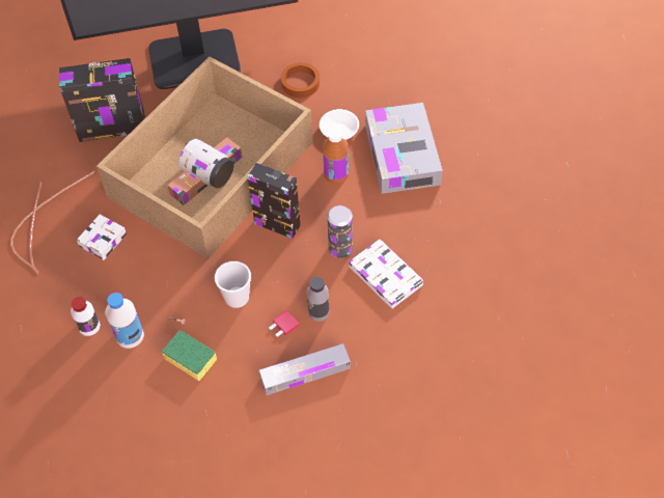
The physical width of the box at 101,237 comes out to 0.09 meters.
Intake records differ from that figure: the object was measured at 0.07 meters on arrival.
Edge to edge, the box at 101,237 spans 0.07 meters.
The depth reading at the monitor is 1.99 meters.
